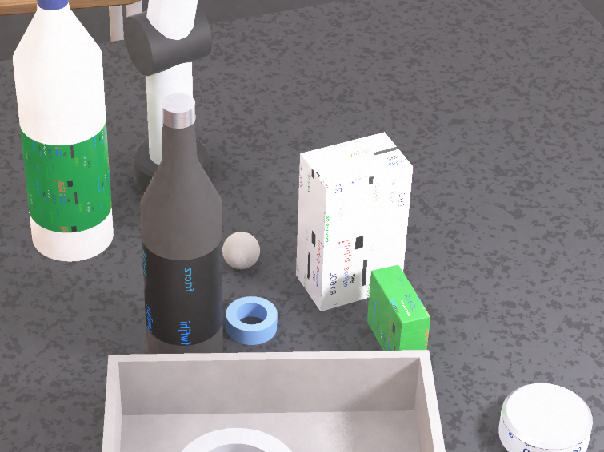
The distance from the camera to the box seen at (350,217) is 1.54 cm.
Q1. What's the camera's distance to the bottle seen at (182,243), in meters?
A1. 1.42 metres

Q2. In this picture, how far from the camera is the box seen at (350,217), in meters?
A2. I think there's been a mix-up: it looks like 1.54 metres, not 1.54 cm.

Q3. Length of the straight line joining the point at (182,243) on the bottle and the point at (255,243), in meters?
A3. 0.22 metres

